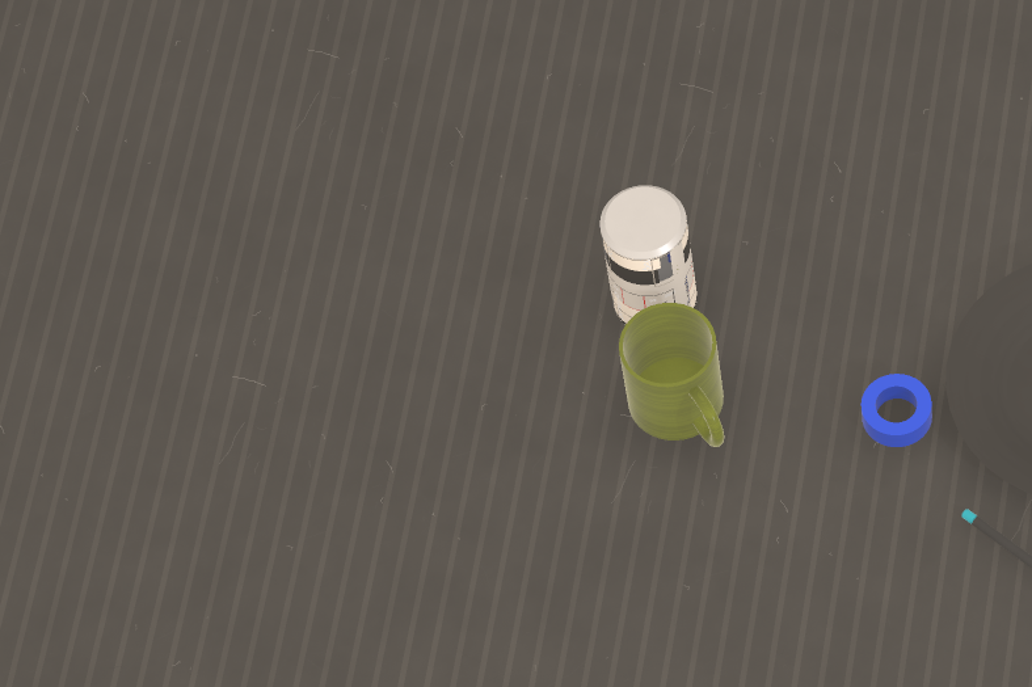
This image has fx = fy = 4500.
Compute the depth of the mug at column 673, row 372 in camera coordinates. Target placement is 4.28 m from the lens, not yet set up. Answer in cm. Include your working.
Physical size ≈ 10.6 cm
Edge pixels: (662, 303), (680, 439)
Size in the image = √((680 - 662)² + (439 - 303)²) = 137 px
Distance from the camera = focal length × physical size / size in the image = 4500 × 10.6 / 137 = 348.2 cm
